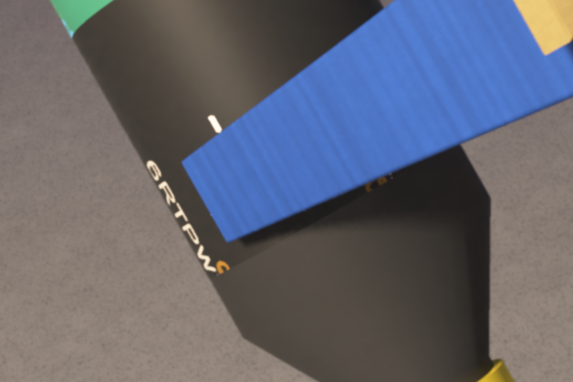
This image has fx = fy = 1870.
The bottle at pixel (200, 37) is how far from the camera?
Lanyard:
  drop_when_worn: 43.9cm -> About 35.7cm from the camera.
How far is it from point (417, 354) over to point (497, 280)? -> Roughly 202.8cm.
